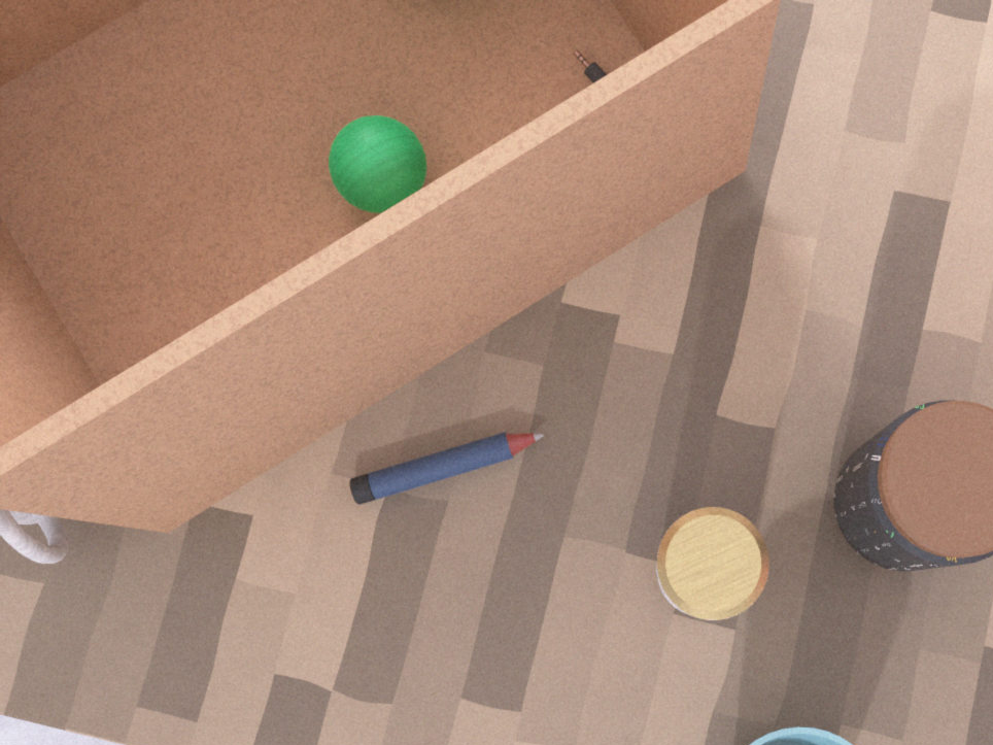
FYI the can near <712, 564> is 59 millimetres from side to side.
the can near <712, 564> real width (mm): 59
